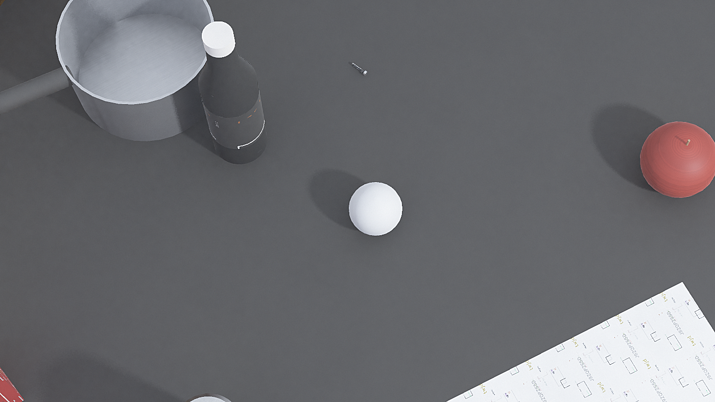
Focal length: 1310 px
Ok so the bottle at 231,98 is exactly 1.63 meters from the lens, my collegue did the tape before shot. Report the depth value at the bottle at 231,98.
1.63 meters

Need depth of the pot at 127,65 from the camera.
1.86 meters

